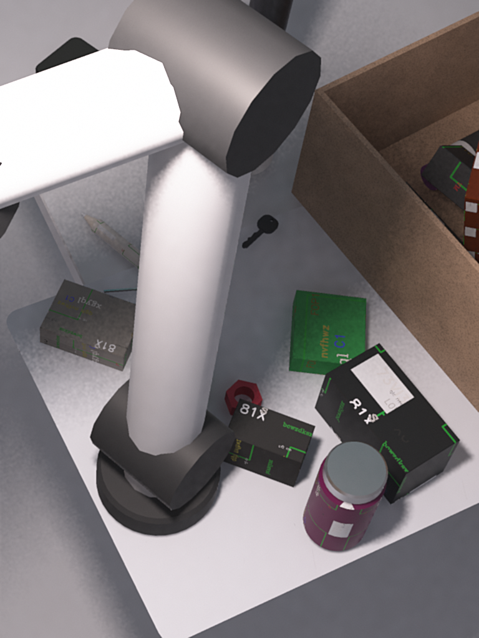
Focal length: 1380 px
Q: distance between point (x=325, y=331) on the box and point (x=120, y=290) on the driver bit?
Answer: I'd say 0.22 metres.
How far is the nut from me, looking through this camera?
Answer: Maybe 1.37 metres.
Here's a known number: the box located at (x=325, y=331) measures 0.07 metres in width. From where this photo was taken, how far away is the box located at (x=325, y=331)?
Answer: The depth is 1.3 metres.
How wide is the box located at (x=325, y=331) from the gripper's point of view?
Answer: 0.07 metres
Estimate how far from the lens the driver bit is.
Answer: 1.33 metres.
